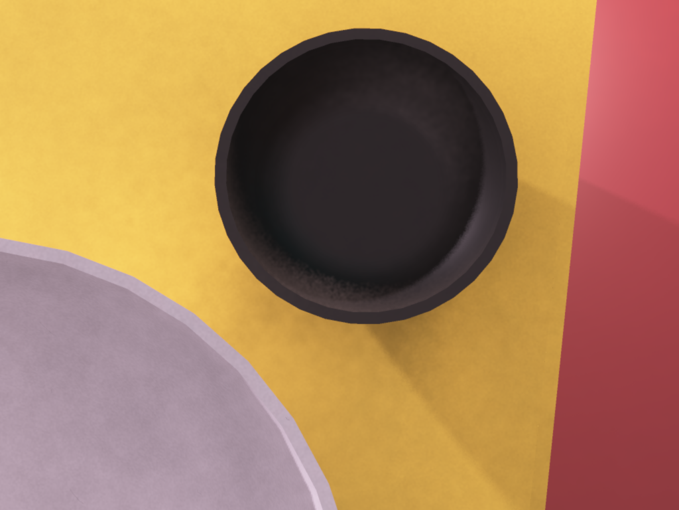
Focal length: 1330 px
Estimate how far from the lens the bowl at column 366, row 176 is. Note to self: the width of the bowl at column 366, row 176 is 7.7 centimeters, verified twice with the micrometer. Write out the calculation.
Physical size = 7.7 cm (as stated)
Edges: (215, 176), (517, 176)
Size in the image = 517 − 215 = 302 px
Depth = focal length × physical size / size in the image = 1330 × 7.7 / 302 = 33.9 cm
